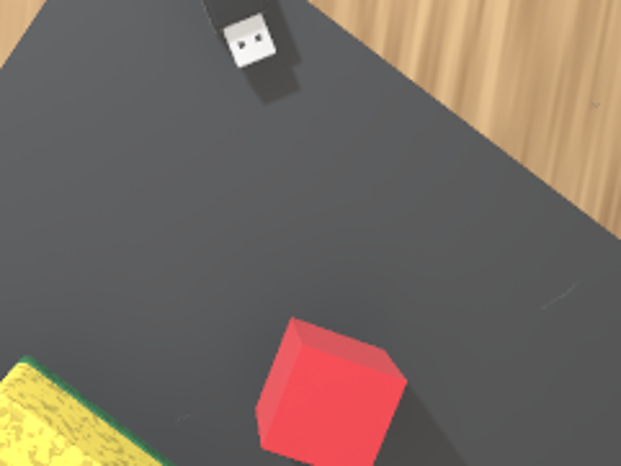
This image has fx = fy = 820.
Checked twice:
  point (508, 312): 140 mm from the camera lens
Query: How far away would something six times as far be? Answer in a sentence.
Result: Going by the figure you gave, it's 840 mm.
